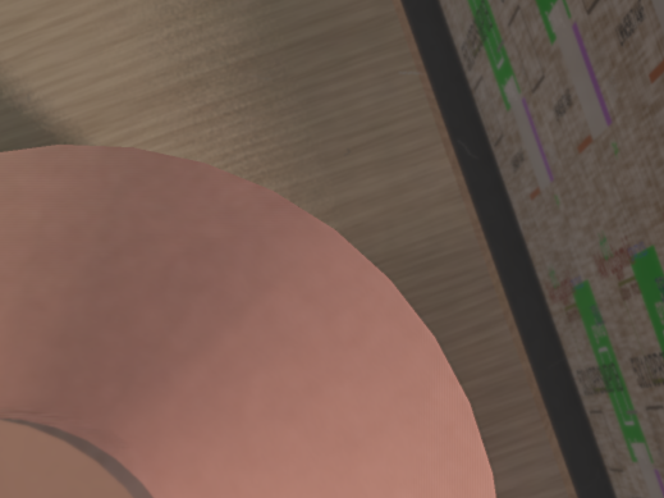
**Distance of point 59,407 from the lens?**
171 mm

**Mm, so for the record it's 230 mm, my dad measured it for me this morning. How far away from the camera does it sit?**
230 mm

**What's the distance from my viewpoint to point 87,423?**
228 mm

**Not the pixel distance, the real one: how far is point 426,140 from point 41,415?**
404 mm

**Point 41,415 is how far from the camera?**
223 mm

